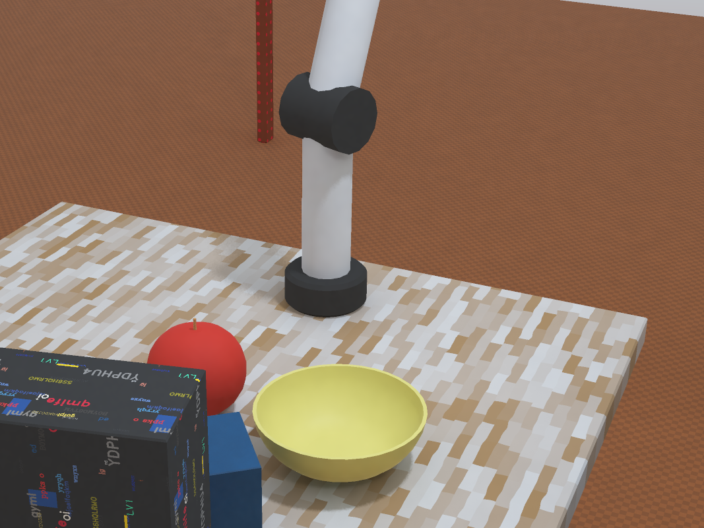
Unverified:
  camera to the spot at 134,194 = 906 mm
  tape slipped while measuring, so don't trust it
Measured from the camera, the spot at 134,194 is 3231 mm away.
